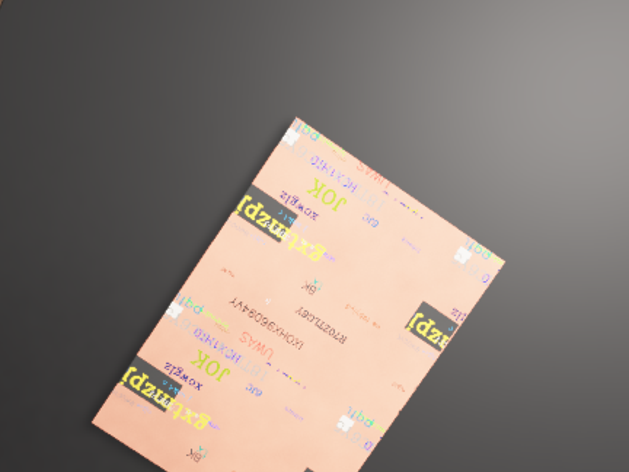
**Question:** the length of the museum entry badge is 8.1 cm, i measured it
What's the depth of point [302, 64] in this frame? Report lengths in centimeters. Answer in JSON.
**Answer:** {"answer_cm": 37.2}

